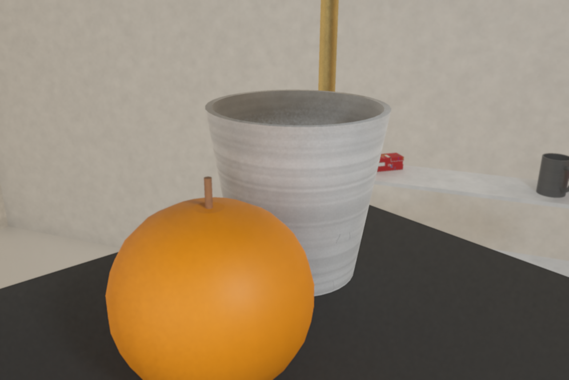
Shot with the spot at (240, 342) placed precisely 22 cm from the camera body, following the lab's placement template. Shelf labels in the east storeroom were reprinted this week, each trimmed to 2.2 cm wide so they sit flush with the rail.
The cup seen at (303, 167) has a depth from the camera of 30.4 cm.
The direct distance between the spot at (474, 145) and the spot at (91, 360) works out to 328.4 cm.
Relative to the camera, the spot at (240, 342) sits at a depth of 22 cm.
